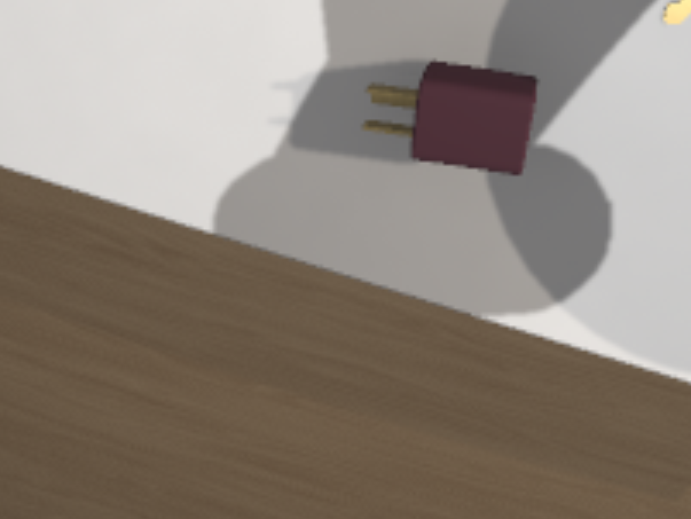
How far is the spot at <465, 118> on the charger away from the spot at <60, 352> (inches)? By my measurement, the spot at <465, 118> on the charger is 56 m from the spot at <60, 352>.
It looks closer to 56.4 inches, so I'd double-check that 56 m.

